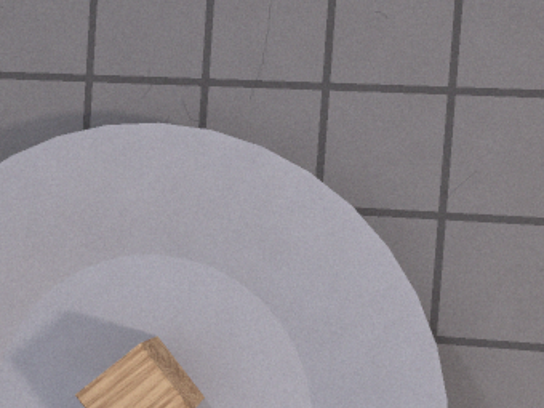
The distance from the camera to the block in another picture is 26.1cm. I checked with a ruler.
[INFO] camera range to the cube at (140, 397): 22.8cm.
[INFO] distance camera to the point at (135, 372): 22.8cm.
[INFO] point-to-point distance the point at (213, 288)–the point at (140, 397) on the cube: 4.9cm.
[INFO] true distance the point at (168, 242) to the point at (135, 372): 5.1cm.
